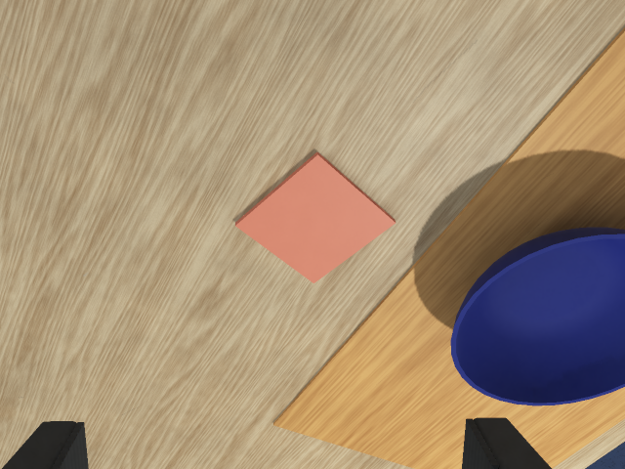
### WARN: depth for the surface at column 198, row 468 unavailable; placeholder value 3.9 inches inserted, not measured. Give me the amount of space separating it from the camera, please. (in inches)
About 19.9 inches.

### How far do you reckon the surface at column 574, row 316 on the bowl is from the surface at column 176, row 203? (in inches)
About 10.3 inches.

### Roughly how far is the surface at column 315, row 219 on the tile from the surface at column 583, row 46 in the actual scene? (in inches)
About 6.2 inches.

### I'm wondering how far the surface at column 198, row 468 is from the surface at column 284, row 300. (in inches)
About 8.1 inches.

